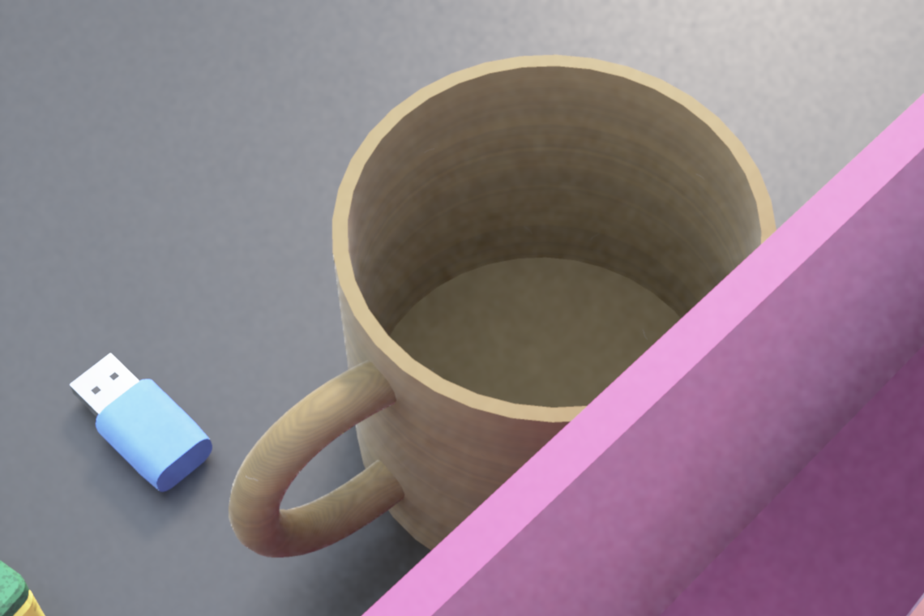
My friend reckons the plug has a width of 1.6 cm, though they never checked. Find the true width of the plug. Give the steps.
Distance from the camera ≈ 38.8 cm
Edges: (112, 446), (165, 394)
Apparent size = √((165 − 112)² + (446 − 394)²) = 74 px
Focal length ≈ 1720 px
True size = distance from the camera × apparent size ÷ focal length = 38.8 × 74 ÷ 1720 = 1.7 cm
